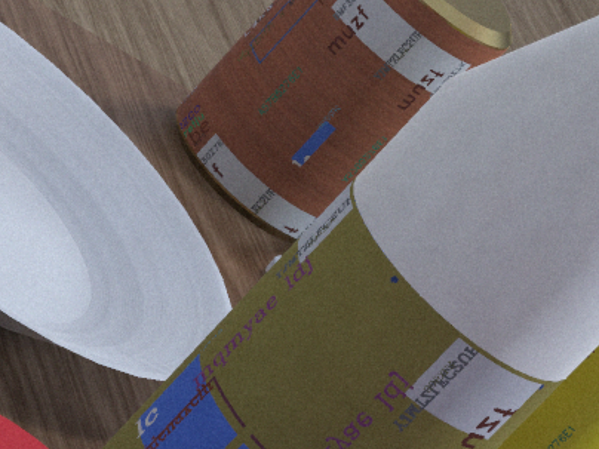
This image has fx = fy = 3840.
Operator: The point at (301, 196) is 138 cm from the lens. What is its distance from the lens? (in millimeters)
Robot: 1380
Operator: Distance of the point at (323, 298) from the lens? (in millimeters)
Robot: 987
